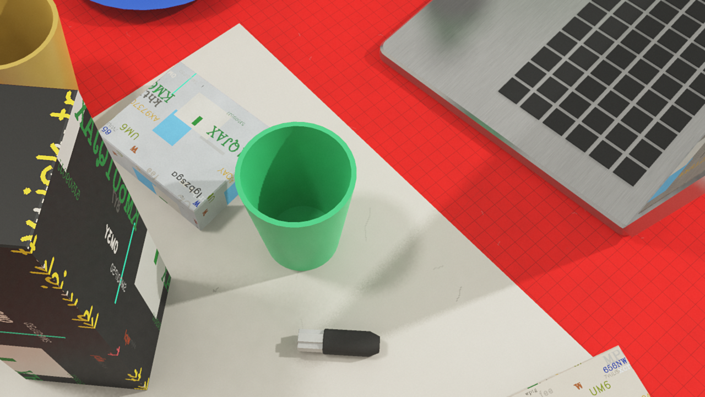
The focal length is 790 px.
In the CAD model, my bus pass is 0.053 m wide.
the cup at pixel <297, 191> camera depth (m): 0.498
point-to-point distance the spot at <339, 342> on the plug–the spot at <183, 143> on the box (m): 0.163
